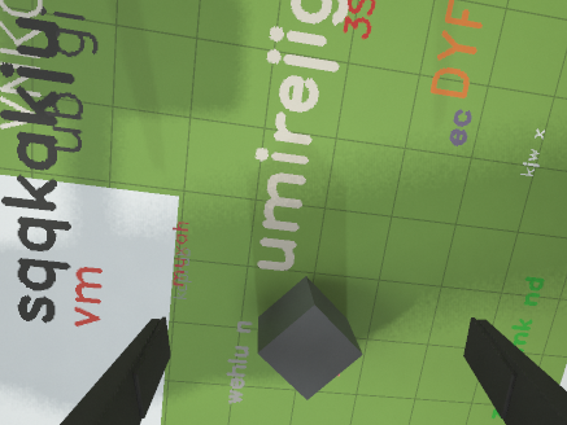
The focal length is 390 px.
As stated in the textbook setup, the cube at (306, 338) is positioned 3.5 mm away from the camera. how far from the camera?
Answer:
It looks closer to 139 mm, so I'd double-check that 3.5 mm.
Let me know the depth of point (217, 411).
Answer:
174 mm
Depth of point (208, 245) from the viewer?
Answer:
158 mm
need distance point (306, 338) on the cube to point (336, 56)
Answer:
105 mm
